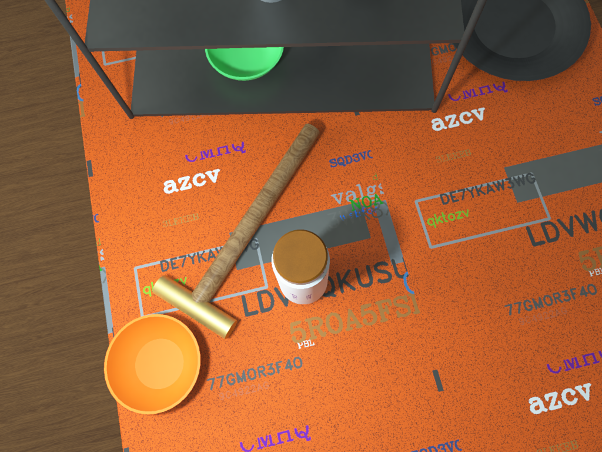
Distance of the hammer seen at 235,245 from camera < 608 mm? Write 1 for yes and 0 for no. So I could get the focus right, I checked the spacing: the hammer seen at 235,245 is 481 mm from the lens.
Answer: 1
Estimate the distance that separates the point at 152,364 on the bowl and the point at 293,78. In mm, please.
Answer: 317 mm
